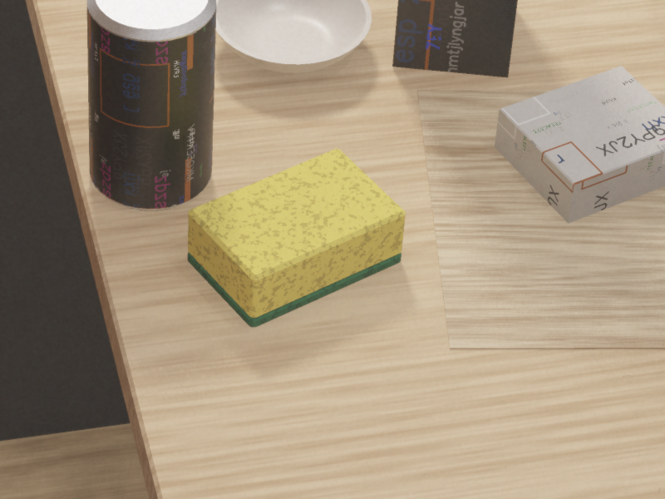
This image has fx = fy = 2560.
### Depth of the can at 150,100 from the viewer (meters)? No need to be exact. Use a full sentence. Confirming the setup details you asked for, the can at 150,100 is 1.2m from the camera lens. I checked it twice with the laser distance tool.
Relative to the camera, the can at 150,100 sits at a depth of 1.2m.

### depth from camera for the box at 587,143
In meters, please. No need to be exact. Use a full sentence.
Measured from the camera, the box at 587,143 is 1.3m away.

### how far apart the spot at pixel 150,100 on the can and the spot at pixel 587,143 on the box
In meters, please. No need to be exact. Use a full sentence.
The Euclidean distance from the spot at pixel 150,100 on the can to the spot at pixel 587,143 on the box measures 0.2m.

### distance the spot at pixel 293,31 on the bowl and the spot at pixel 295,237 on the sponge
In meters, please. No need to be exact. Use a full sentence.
The vector from the spot at pixel 293,31 on the bowl to the spot at pixel 295,237 on the sponge has a length of 0.2m.

